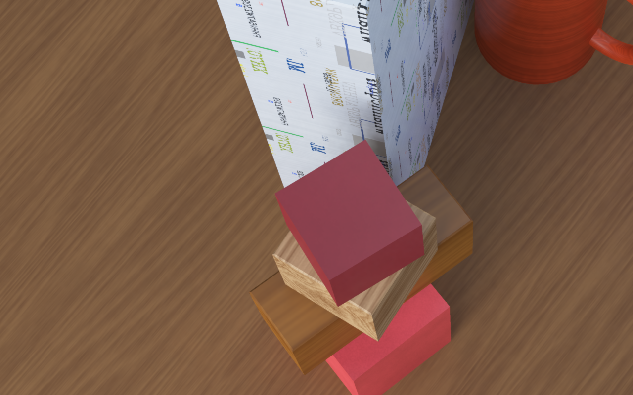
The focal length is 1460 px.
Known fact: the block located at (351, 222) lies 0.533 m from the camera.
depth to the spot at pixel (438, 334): 0.692 m
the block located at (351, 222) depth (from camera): 0.533 m
